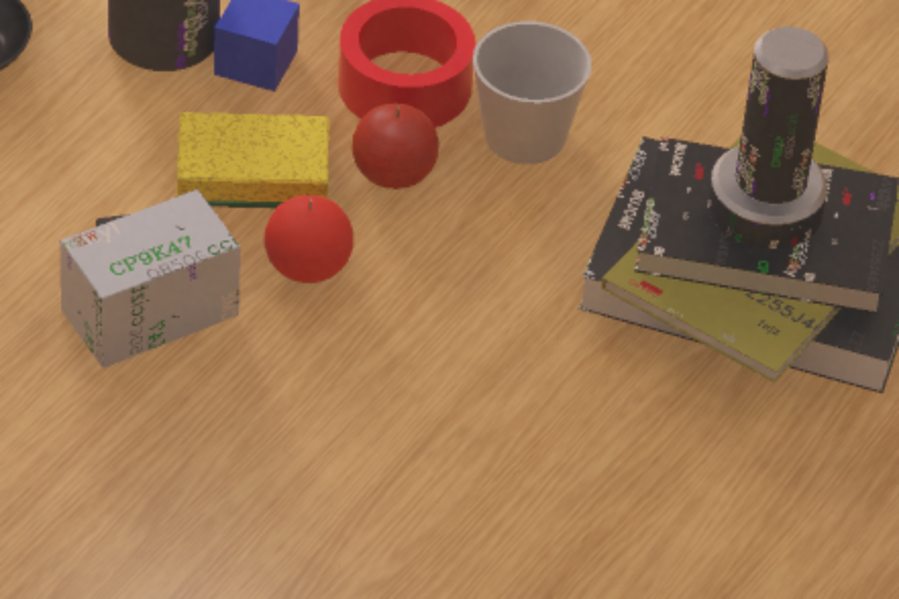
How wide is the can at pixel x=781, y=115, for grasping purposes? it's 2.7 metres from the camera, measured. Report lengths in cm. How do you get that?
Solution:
Distance from the camera ≈ 270.0 cm (as stated)
Endpoints: (746, 109), (817, 121)
Size in the image = sqrt((817 - 746)^2 + (121 - 109)^2) = 72 px
Focal length ≈ 3810 px
Physical size = distance from the camera * size in the image / focal length = 270.0 * 72 / 3810 = 5.1 cm
